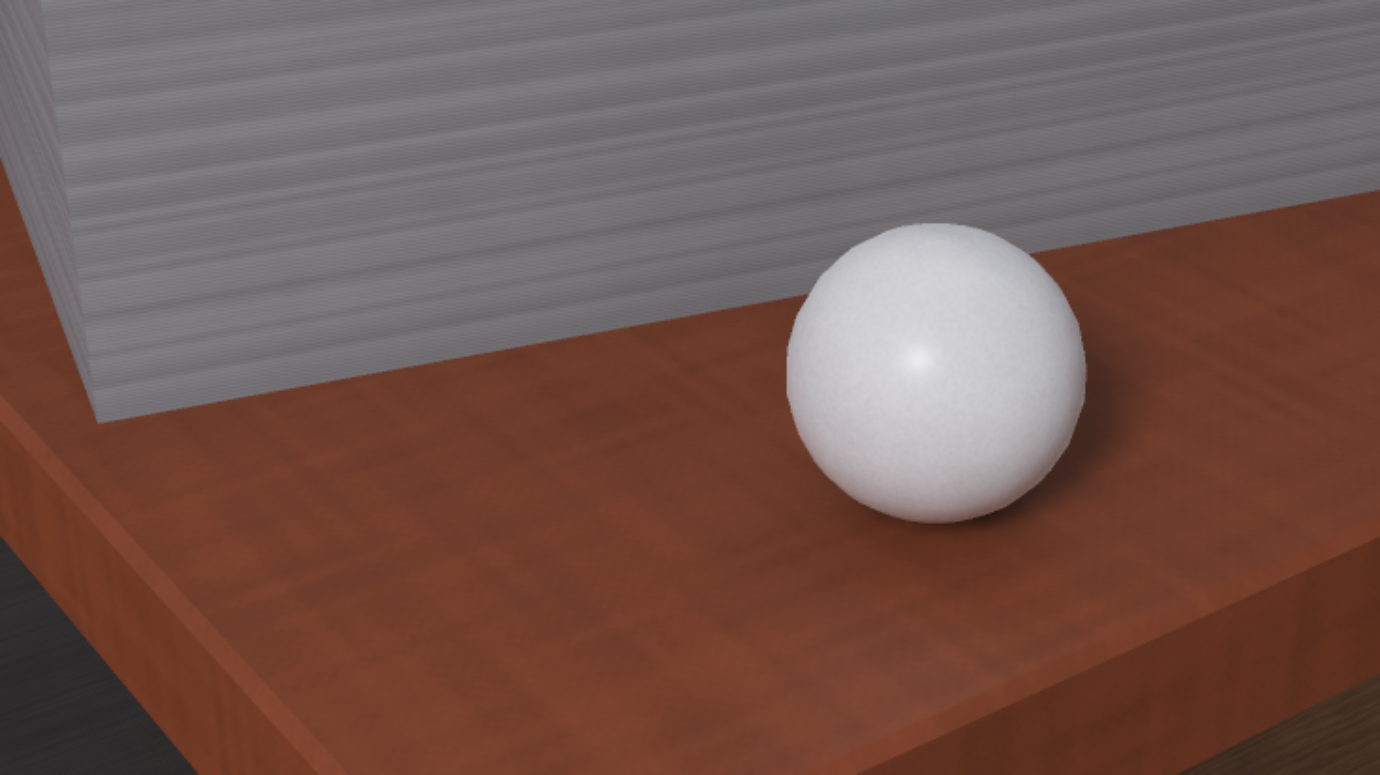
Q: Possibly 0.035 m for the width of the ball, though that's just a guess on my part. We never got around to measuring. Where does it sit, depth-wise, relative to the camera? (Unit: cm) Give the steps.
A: Real span ≈ 4.2 cm
Opposite edges: (787, 373), (1086, 373)
Apparent span = 1086 − 787 = 299 px
Focal length ≈ 2430 px
Distance = focal length × real span / apparent span = 2430 × 4.2 / 299 = 34.1 cm
